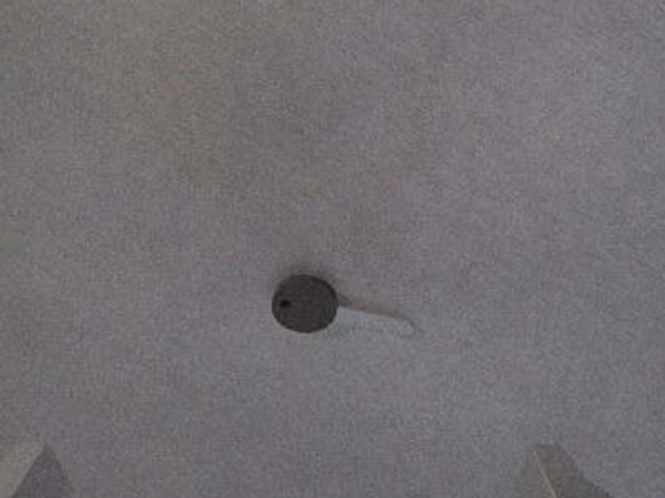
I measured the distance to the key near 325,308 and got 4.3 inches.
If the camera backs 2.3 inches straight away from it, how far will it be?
That comes to 6.6 inches.
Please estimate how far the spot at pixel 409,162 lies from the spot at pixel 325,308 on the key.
It comes to 1.6 inches.
